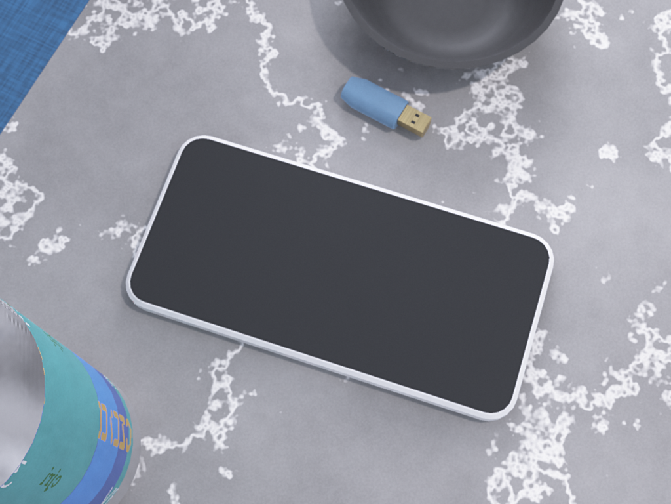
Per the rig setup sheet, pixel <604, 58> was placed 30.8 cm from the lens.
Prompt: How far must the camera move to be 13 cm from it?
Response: 17.8 cm.

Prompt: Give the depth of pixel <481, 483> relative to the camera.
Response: 26.7 cm.

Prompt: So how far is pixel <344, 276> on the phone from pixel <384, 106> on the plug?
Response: 5.6 cm.

